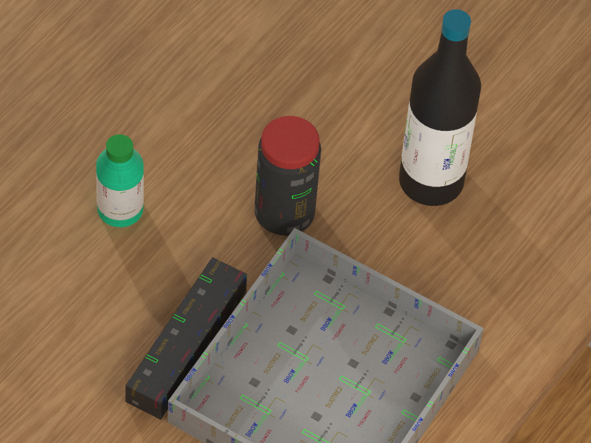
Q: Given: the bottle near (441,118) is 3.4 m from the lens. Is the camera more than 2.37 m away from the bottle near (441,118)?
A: Yes.
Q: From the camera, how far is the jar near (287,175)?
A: 3.41 m.
